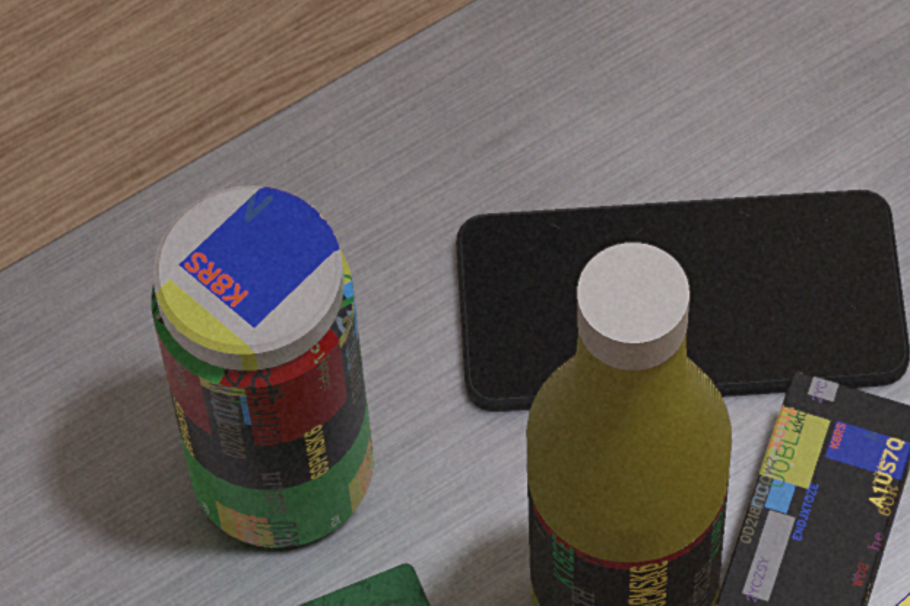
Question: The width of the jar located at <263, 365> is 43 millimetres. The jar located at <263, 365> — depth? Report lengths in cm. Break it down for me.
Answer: Actual size = 4.3 cm (from the question)
Edge pixels: (167, 378), (362, 354)
Apparent size = sqrt((362 - 167)^2 + (378 - 354)^2) = 196 px
Focal length ≈ 3560 px
Depth = focal length * actual size / apparent size = 3560 * 4.3 / 196 = 78.1 cm
